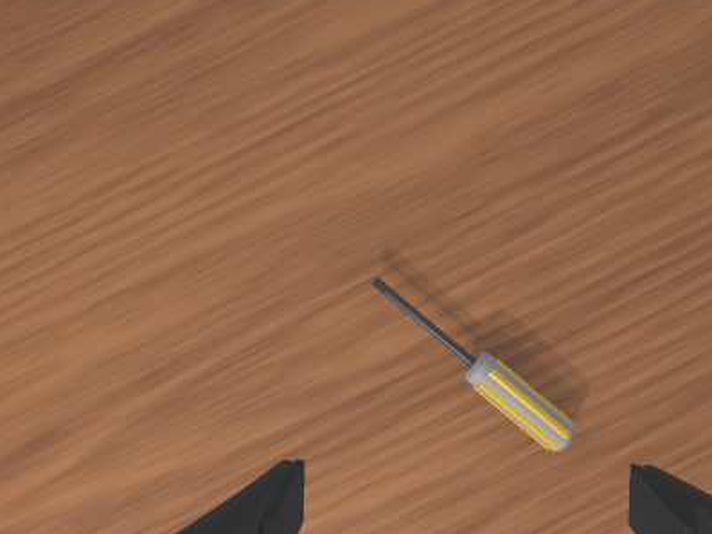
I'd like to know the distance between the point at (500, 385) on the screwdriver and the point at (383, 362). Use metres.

I'd say 0.077 m.

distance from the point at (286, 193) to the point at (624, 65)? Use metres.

roughly 0.232 m

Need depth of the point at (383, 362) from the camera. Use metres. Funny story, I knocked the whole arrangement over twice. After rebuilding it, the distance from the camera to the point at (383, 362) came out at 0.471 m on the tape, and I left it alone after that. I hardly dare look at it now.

0.471 m from the camera.

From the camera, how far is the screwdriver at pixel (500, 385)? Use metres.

Depth: 0.445 m.

